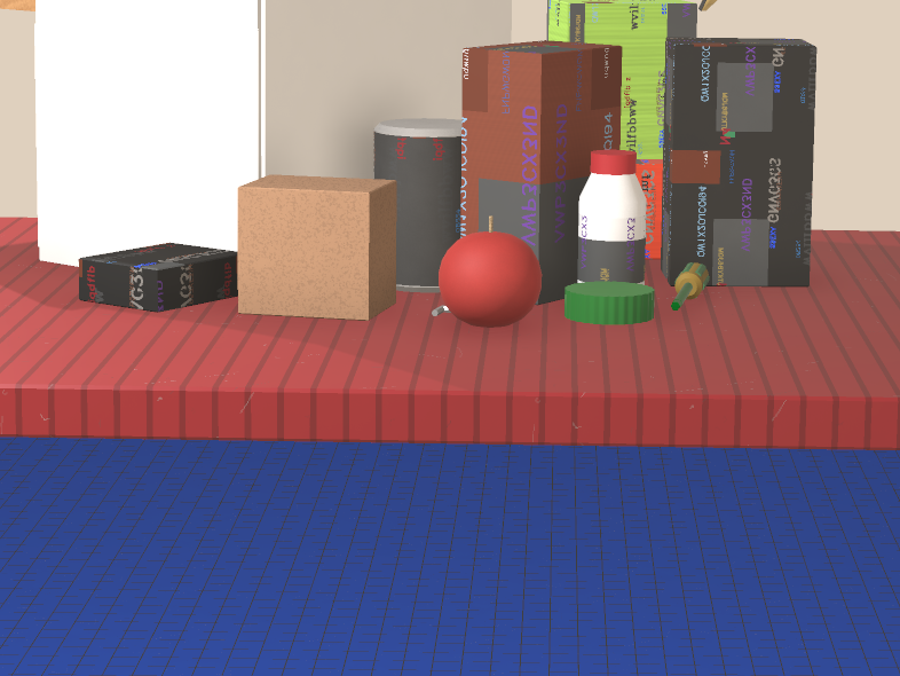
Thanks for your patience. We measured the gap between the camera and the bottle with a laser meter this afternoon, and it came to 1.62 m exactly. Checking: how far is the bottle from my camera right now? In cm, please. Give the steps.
Distance from the camera = 162.0 cm (your figure)
No estimate is needed, so the answer is 162.0 cm.
